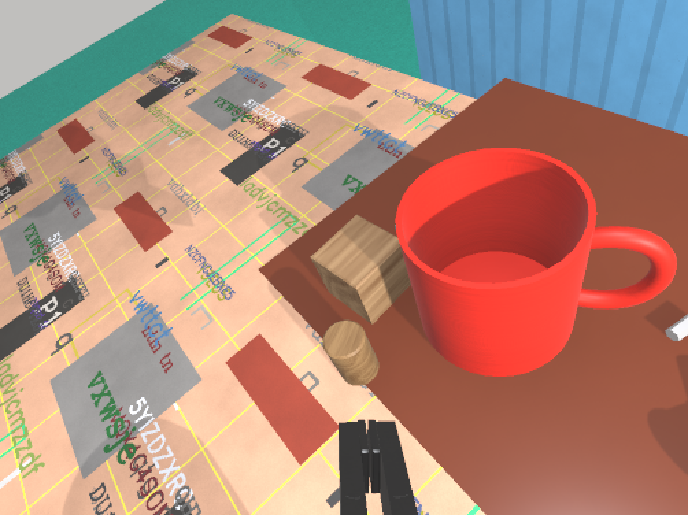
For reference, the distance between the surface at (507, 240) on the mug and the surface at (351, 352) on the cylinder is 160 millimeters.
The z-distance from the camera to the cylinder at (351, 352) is 314 millimeters.
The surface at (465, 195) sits 337 millimeters from the camera.
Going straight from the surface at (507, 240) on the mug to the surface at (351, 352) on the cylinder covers 160 millimeters.
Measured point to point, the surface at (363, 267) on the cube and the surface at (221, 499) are 197 millimeters apart.
